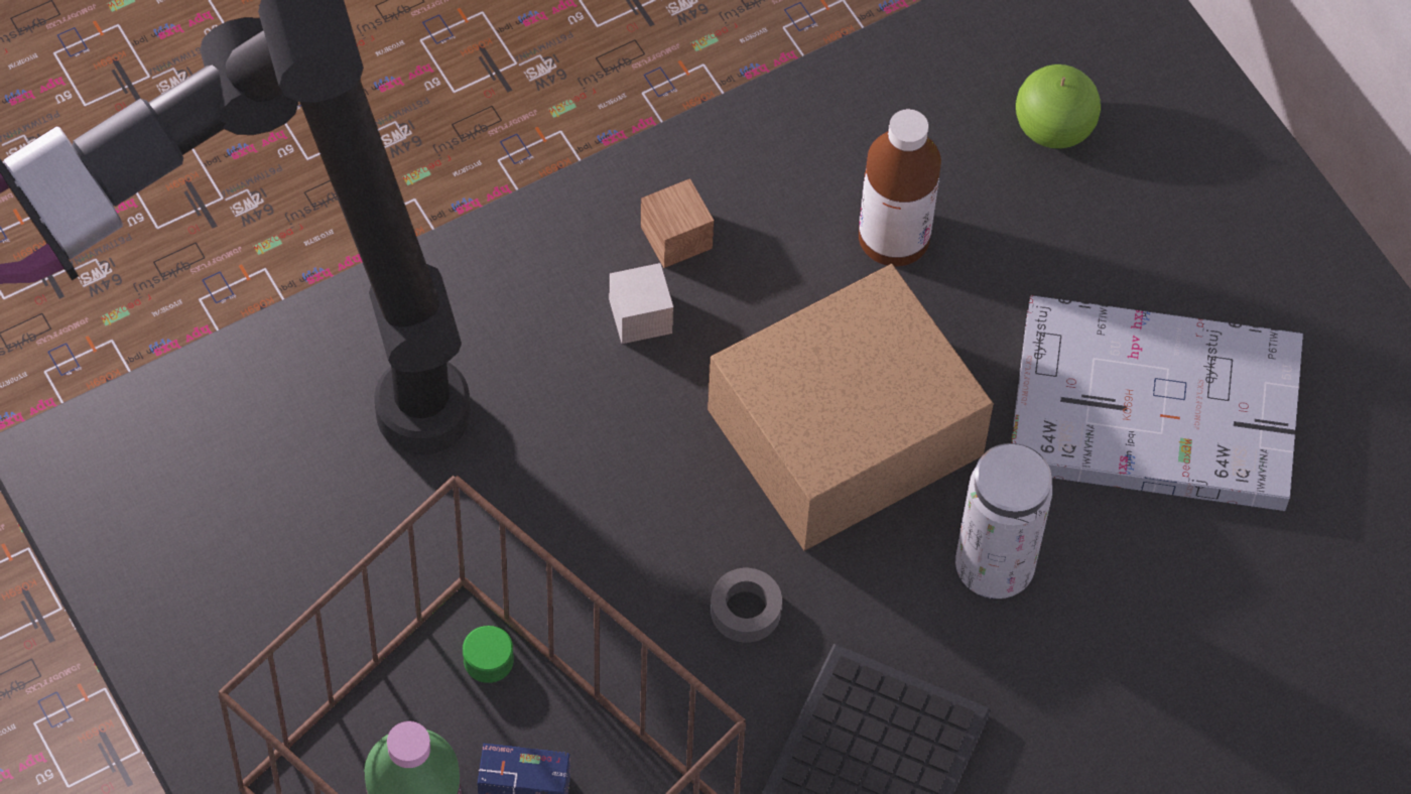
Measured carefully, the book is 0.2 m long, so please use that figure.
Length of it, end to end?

0.2 m end to end.

